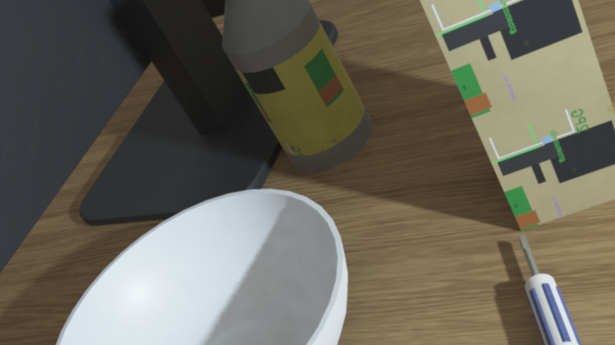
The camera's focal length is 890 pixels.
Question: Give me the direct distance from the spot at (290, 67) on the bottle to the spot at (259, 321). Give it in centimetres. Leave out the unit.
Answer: 15.6

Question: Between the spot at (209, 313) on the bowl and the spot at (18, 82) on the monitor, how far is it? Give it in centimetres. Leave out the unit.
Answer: 18.4

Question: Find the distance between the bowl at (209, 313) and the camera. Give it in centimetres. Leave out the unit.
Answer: 52

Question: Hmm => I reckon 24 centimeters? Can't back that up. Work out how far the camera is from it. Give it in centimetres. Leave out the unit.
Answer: 52

